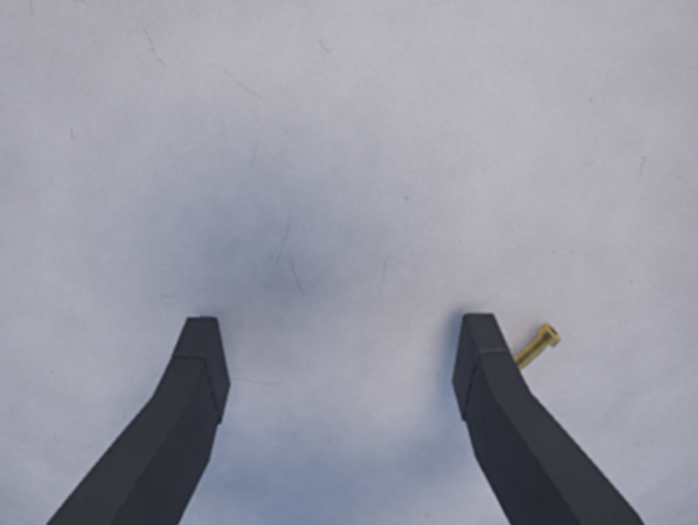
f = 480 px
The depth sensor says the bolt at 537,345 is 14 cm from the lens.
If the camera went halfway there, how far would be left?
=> That comes to 7 cm.
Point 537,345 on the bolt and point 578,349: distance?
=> Straight line: 2.1 cm.
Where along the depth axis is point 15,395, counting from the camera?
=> That's 16 cm.
